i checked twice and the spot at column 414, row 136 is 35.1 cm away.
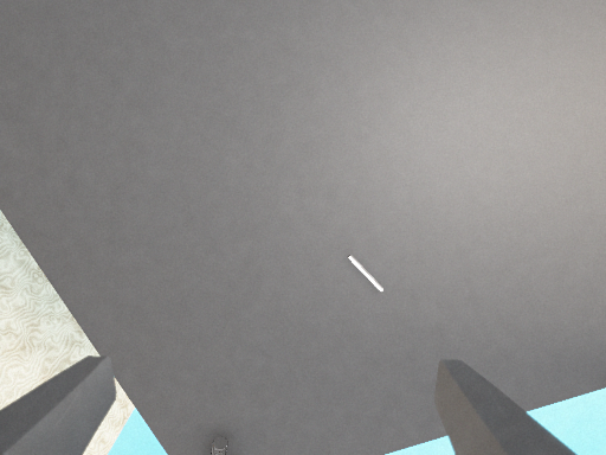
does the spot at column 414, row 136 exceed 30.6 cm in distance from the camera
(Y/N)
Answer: Y.
